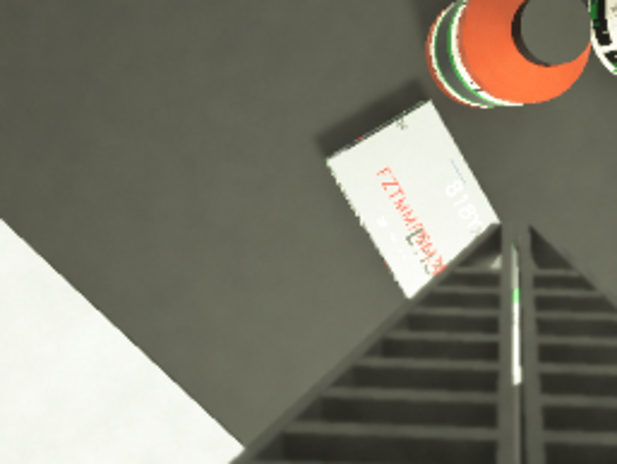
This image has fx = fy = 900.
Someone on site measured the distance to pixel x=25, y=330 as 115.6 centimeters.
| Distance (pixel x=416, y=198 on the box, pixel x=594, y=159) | 10.6 centimeters |
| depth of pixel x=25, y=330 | 115.6 centimeters |
